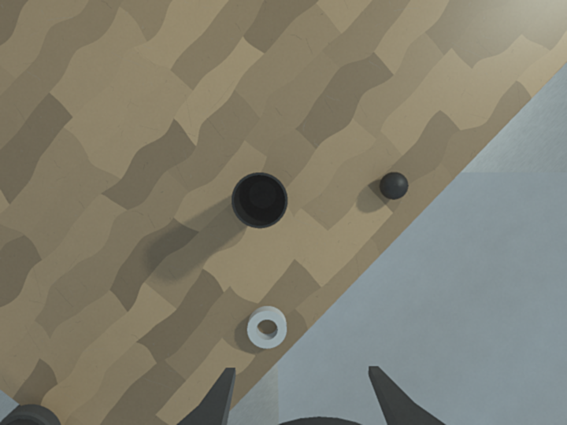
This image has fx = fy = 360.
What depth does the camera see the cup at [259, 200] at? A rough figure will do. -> 52 cm
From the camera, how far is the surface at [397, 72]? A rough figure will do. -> 51 cm
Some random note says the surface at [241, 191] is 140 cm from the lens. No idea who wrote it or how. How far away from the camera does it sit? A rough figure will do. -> 45 cm
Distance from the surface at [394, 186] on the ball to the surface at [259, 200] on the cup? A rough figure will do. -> 19 cm
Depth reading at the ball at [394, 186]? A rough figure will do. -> 49 cm
